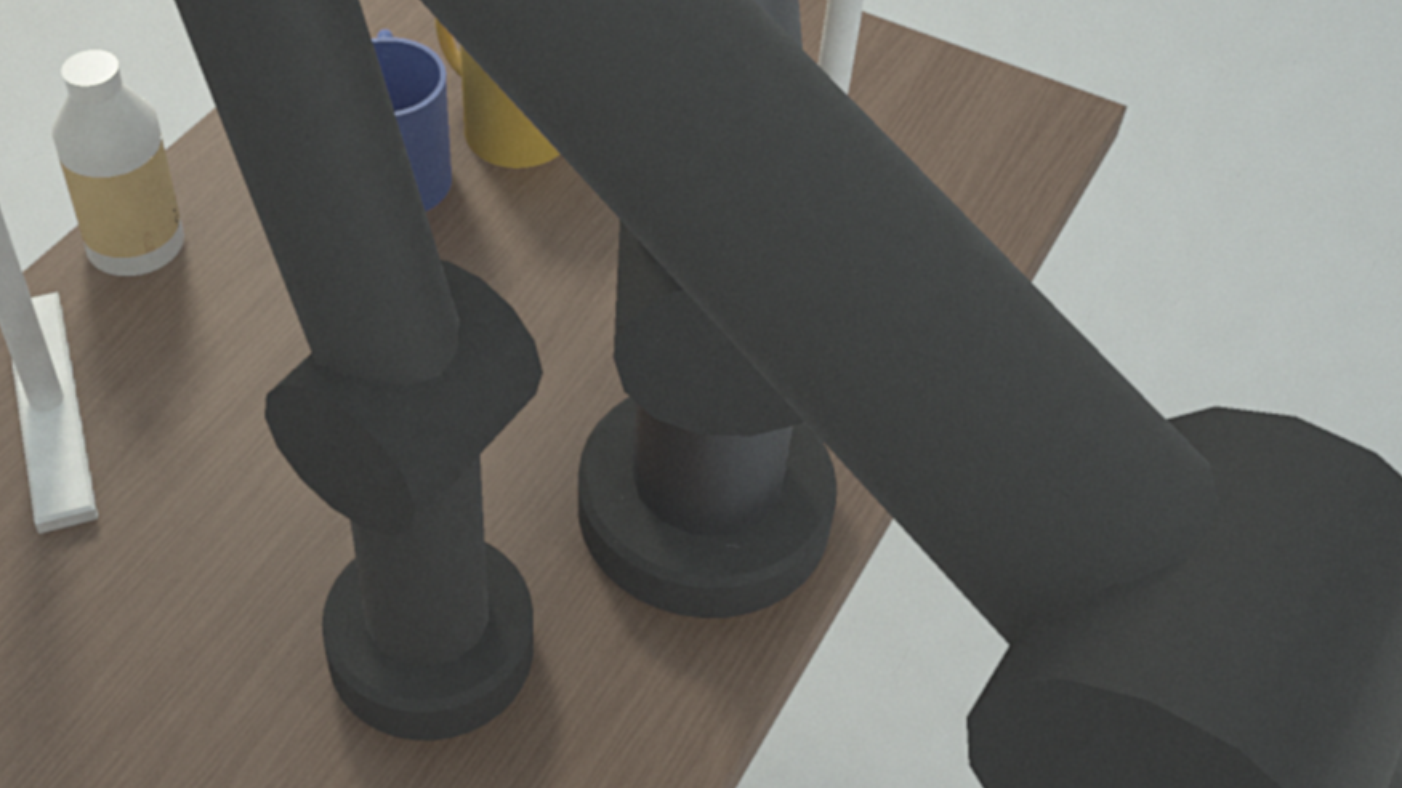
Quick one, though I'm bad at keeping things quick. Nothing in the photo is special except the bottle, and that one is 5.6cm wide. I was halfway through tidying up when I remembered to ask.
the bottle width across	5.6cm
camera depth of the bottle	91.5cm
